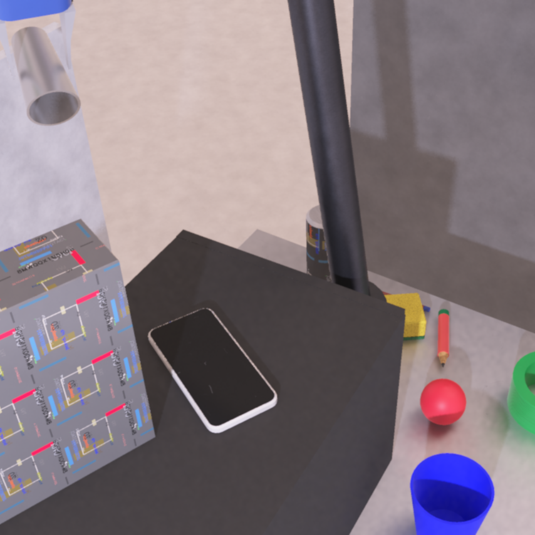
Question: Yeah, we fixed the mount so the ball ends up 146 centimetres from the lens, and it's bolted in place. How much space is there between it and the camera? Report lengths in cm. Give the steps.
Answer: Distance from the camera ≈ 146.0 cm (from the question)
No estimate is needed, so the answer is 146.0 cm.
